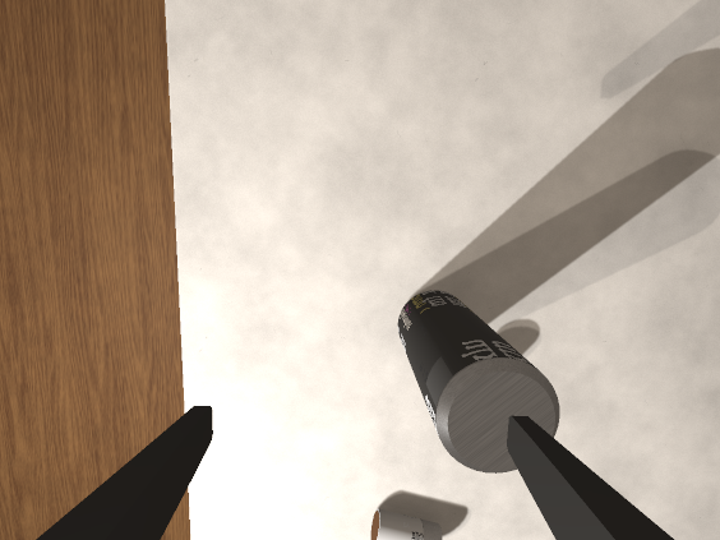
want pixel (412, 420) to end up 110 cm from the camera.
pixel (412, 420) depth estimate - 32 cm
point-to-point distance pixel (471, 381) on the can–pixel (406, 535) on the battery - 21 cm
